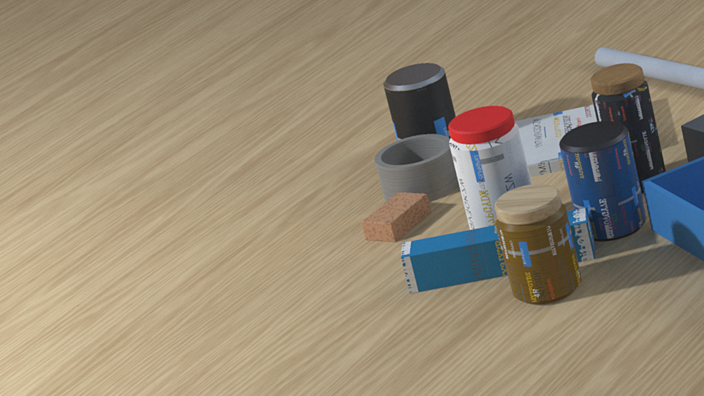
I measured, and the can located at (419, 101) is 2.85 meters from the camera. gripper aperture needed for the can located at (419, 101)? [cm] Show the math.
Distance from the camera ≈ 285.0 cm, as given
Opposite edges: (390, 112), (451, 96)
Span in pixels = √((451 − 390)² + (112 − 96)²) = 63 px
Focal length ≈ 2450 px
Physical span = distance from the camera × span in pixels / focal length = 285.0 × 63 / 2450 = 7.3 cm
